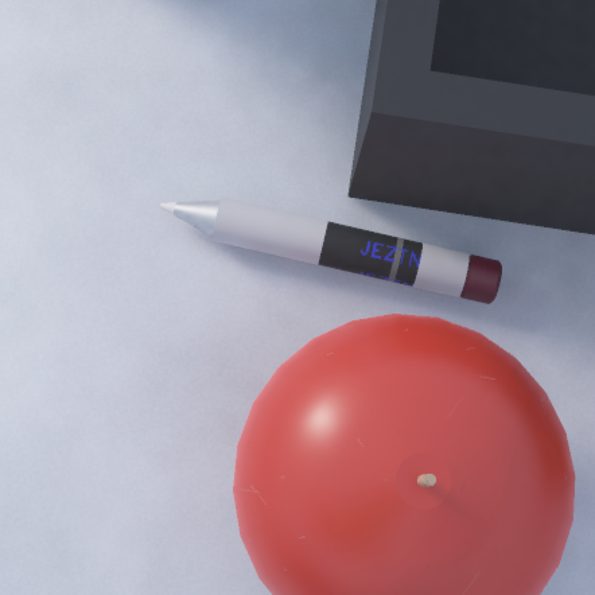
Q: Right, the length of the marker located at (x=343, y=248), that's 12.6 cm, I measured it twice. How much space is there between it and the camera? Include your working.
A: Physical size ≈ 12.6 cm (as stated)
Edges: (160, 205), (500, 283)
Size in pixels = √((500 - 160)² + (283 - 205)²) = 349 px
Focal length ≈ 1170 px
Distance = focal length · physical size / size in pixels = 1170 · 12.6 / 349 = 42.2 cm
